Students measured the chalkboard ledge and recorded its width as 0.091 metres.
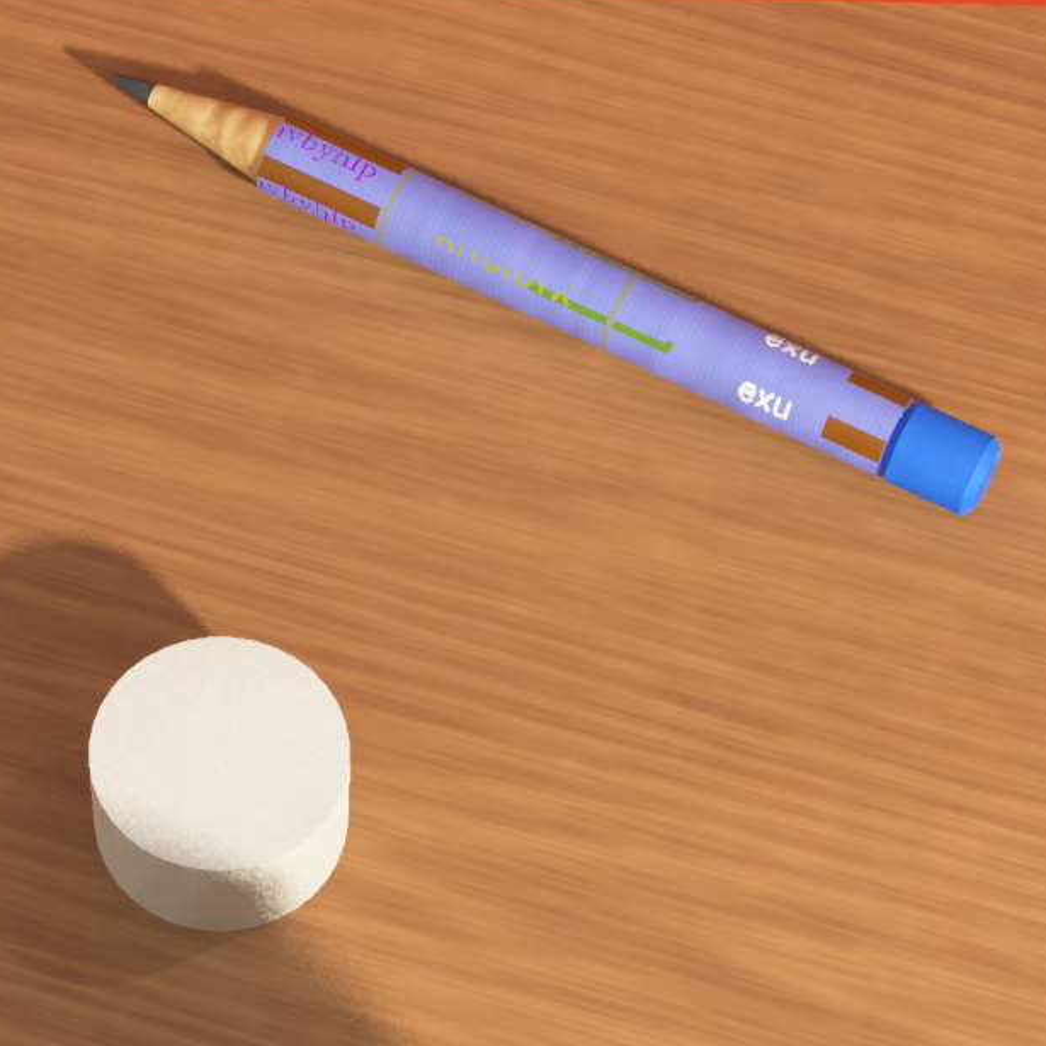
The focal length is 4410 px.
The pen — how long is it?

0.103 metres or so.

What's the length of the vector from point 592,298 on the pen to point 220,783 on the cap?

That's roughly 0.069 metres.

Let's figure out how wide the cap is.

Close to 0.024 metres.

